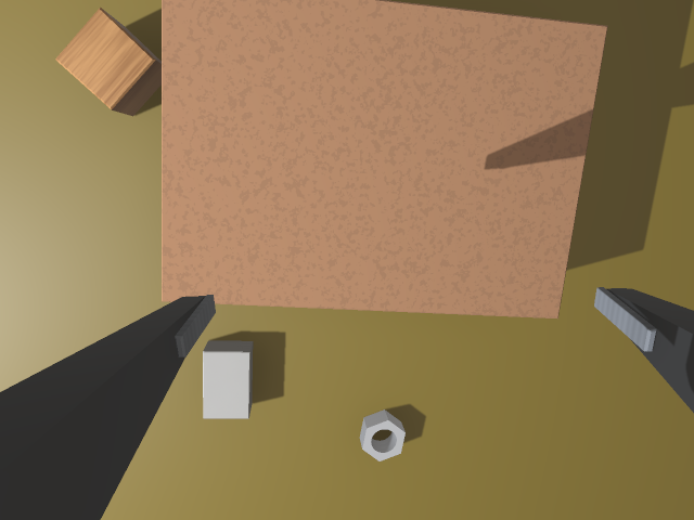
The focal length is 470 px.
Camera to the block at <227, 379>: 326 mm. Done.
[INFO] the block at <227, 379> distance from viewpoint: 326 mm
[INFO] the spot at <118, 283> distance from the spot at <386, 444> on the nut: 231 mm
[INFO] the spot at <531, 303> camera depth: 278 mm
